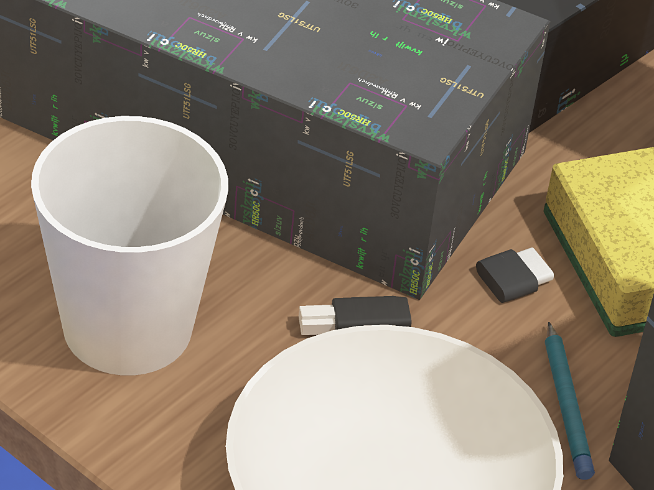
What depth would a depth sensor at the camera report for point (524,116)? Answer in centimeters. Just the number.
103
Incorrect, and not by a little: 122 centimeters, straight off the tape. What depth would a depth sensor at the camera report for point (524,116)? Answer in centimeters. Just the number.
122
